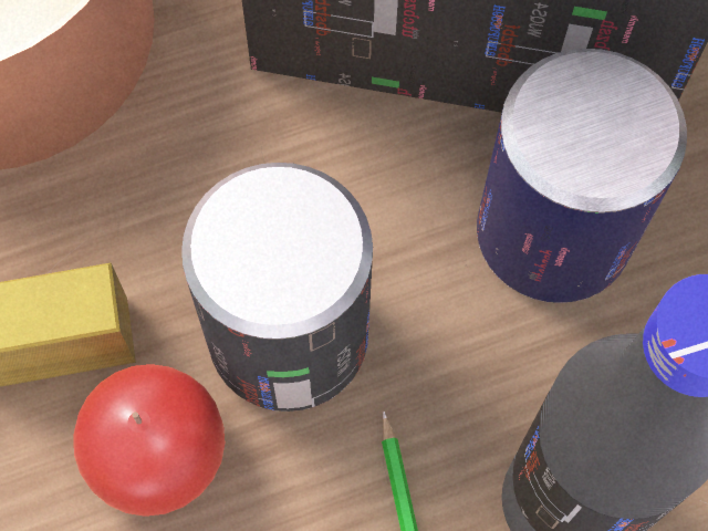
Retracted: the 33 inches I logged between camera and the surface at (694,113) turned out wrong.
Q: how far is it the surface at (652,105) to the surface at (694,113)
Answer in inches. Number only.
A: 5
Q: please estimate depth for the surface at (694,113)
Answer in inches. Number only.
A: 25
